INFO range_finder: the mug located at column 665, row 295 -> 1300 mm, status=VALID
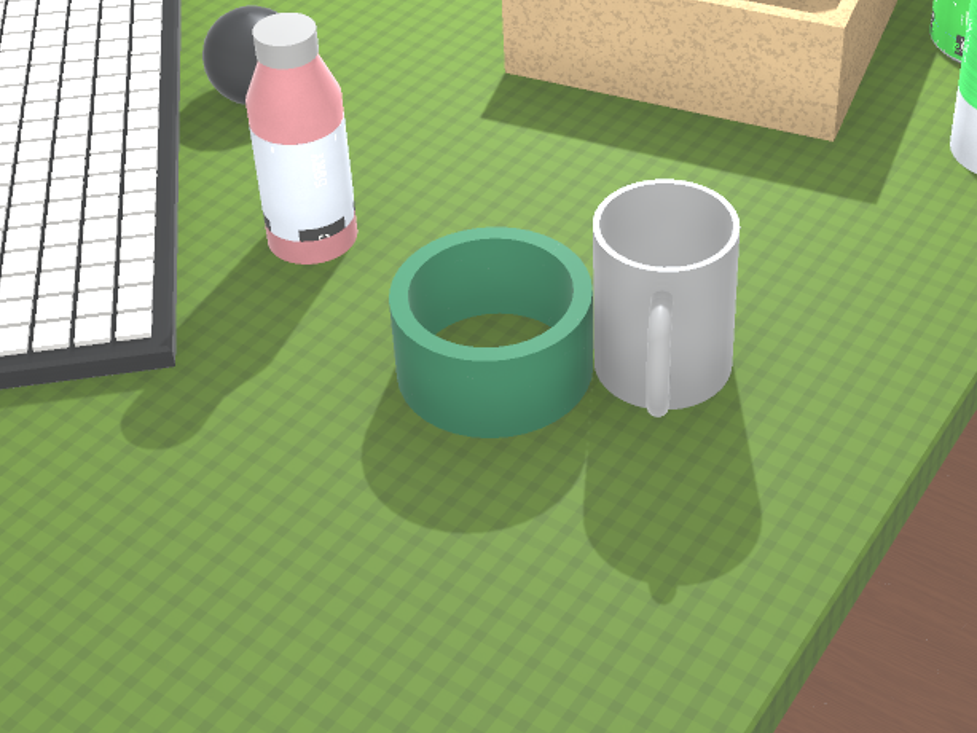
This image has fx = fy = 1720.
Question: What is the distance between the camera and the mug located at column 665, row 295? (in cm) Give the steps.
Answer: Distance = 130.0 cm, as given
Answer: 130.0 cm
